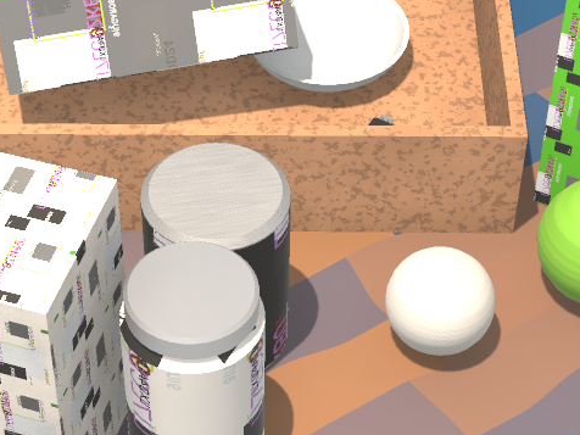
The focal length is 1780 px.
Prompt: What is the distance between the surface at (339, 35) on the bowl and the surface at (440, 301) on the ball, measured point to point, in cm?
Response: 26.1 centimetres

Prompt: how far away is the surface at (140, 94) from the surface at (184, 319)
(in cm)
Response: 30.2 centimetres

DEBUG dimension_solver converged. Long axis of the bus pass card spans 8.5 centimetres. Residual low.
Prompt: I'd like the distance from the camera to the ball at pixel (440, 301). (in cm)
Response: 90.4 centimetres

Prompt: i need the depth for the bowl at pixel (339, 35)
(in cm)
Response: 110.9 centimetres

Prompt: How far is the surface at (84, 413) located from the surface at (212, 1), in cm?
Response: 27.3 centimetres

